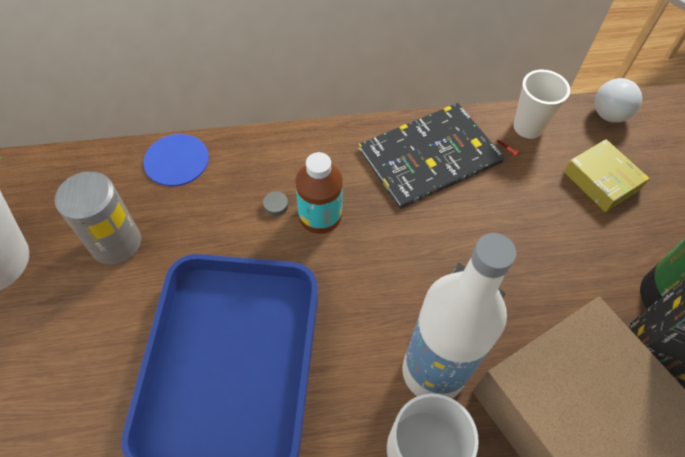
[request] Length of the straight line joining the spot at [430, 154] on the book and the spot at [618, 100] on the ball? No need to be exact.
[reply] around 29 cm
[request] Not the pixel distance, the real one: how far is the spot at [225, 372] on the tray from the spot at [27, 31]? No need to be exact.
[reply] around 80 cm
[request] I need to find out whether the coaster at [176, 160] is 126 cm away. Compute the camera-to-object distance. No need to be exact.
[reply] around 84 cm
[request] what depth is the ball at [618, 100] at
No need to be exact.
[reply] around 84 cm
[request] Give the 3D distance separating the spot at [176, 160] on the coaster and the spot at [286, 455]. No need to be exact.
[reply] around 44 cm
